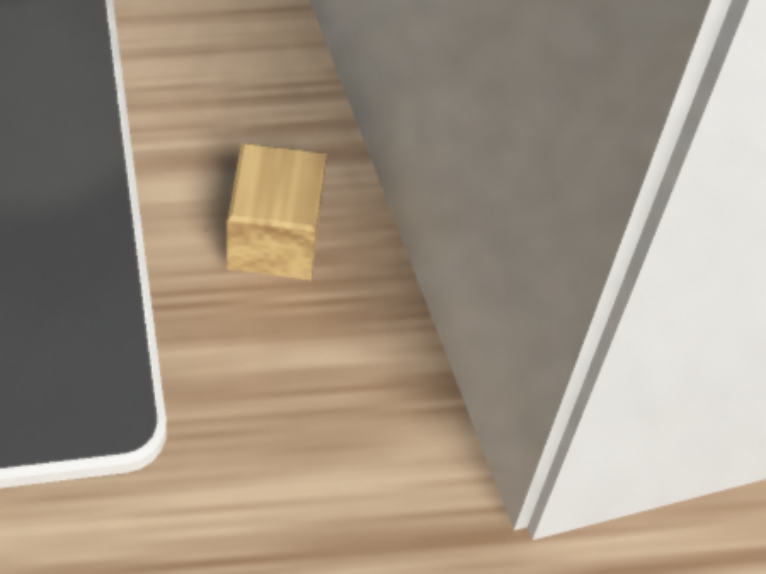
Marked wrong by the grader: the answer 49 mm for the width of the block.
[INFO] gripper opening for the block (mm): 23
